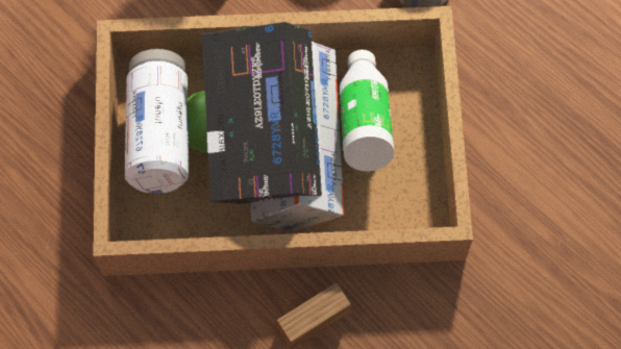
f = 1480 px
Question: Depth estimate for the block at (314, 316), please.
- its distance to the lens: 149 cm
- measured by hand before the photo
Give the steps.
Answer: Depth ≈ 149.0 cm (your figure)
So the depth is 149.0 cm.
